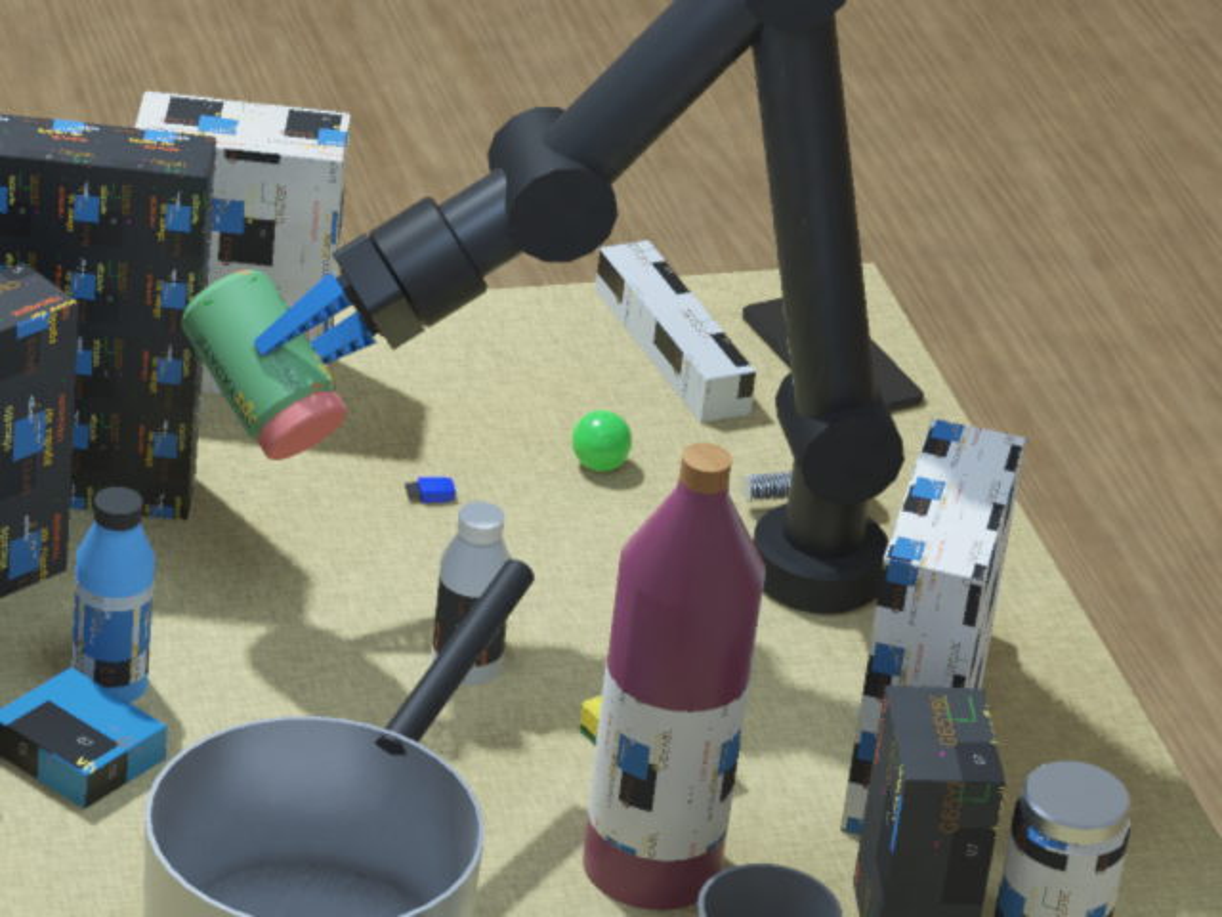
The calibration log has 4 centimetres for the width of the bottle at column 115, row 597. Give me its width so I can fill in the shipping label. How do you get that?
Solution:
Real size = 4.0 cm (your figure)
No estimate is needed, so the answer is 4.0 cm.
